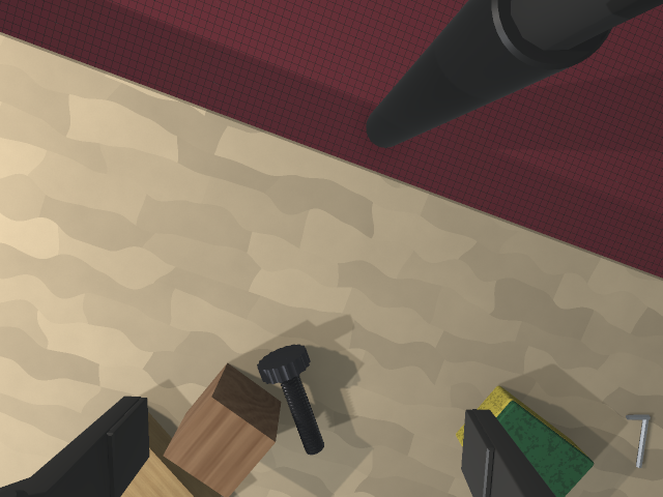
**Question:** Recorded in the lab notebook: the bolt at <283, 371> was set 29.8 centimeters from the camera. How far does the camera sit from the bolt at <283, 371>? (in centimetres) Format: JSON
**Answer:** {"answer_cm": 29.8}

